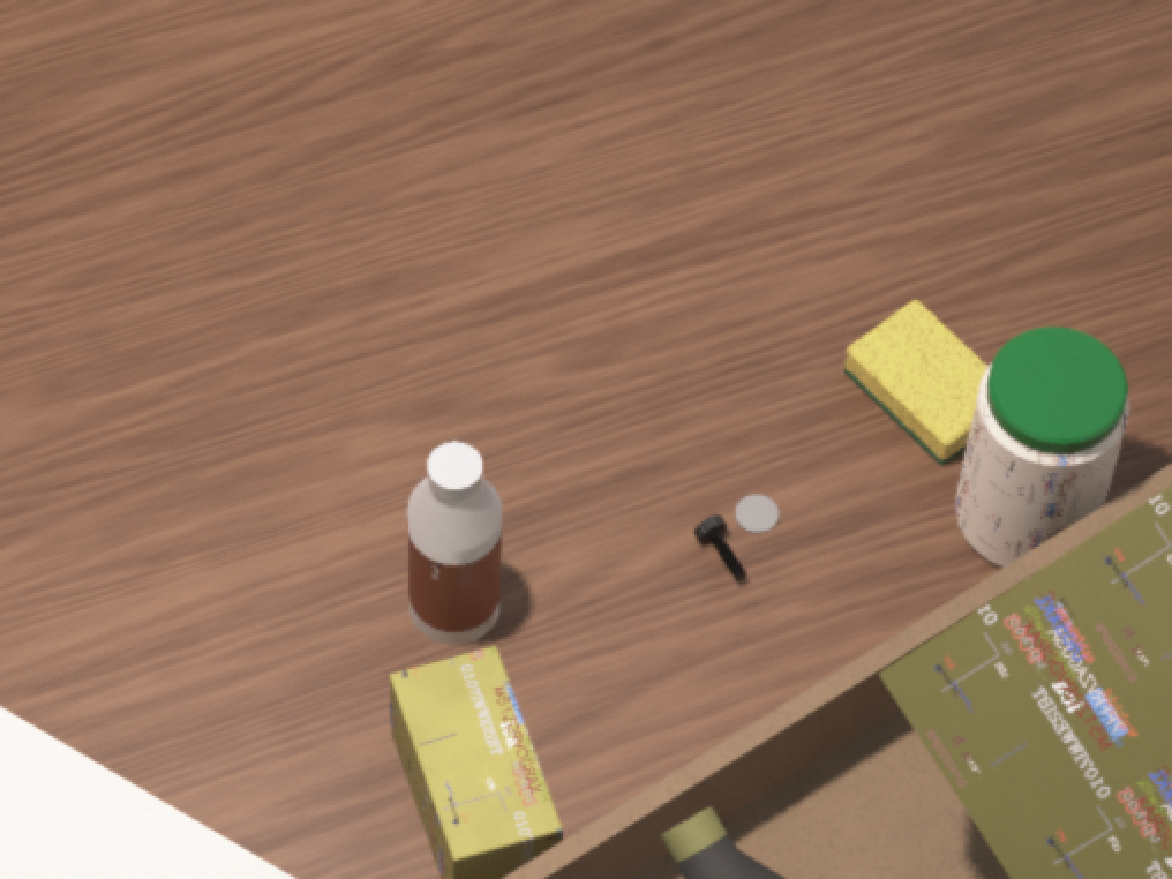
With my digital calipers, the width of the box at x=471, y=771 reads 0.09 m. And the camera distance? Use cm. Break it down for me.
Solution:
True span = 9.0 cm (from the question)
Opposite edges: (414, 793), (534, 752)
Span in the image = √((534 − 414)² + (793 − 752)²) = 127 px
Focal length ≈ 4040 px
Depth = focal length × true span / span in the image = 4040 × 9.0 / 127 = 286.3 cm
